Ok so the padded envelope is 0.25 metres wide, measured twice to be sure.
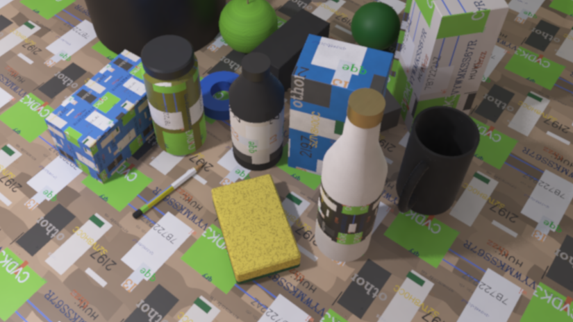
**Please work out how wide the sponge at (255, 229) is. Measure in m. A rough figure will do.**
0.07 metres

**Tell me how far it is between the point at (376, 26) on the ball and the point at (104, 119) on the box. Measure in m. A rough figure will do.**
0.37 metres

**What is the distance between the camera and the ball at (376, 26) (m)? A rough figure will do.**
0.83 metres

